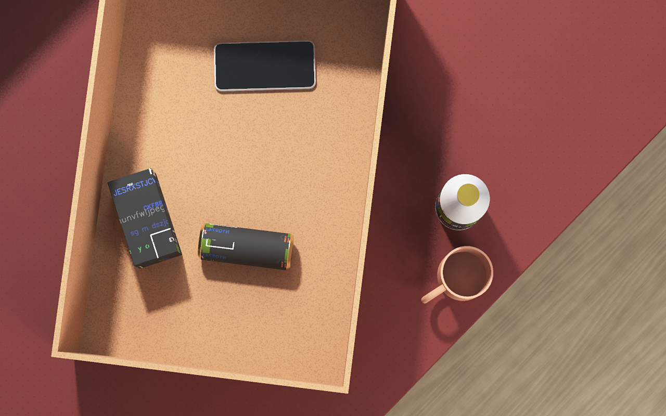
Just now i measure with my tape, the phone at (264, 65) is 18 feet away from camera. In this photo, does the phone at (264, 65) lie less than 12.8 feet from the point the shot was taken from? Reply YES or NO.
NO
